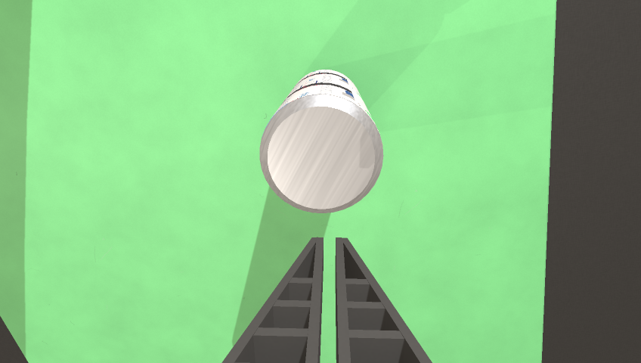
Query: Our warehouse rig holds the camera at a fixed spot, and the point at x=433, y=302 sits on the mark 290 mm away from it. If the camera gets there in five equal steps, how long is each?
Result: It works out to 58 mm.
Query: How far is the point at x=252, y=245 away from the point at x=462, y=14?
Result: Straight line: 205 mm.
